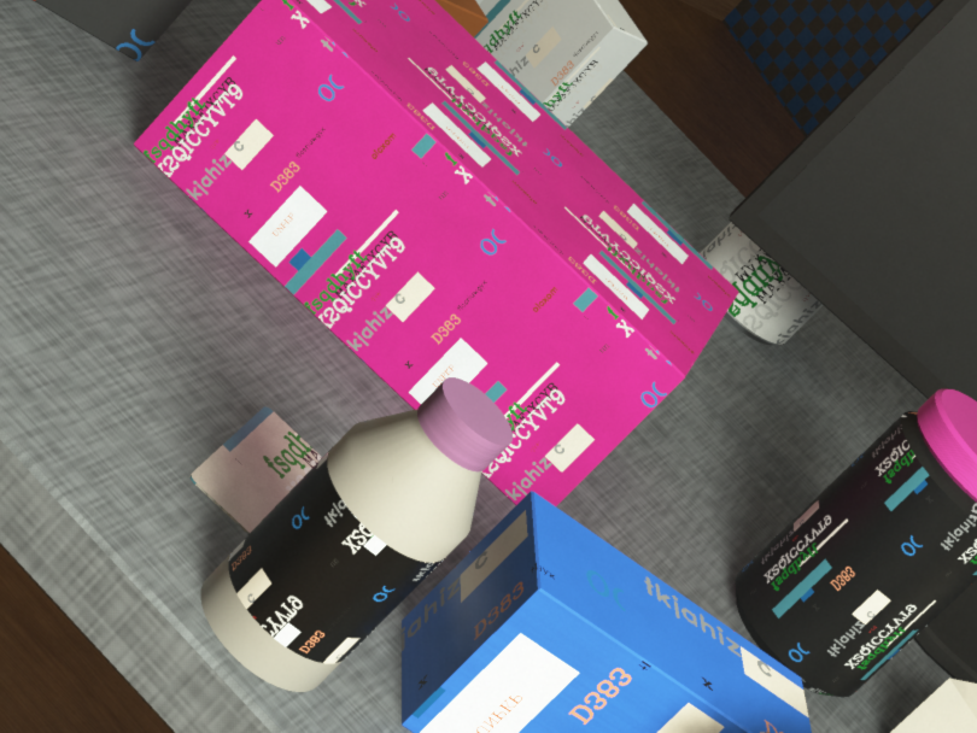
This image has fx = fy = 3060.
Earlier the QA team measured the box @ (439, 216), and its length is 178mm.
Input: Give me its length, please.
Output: The true length of the box @ (439, 216), not its pixel size, is 178mm.
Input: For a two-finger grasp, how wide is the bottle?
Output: In reality, the bottle is 41mm wide.
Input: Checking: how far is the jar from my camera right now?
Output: Measured from the camera, the jar is 1028mm away.
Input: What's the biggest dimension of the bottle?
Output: The span of the bottle along its longest direction is 95mm.
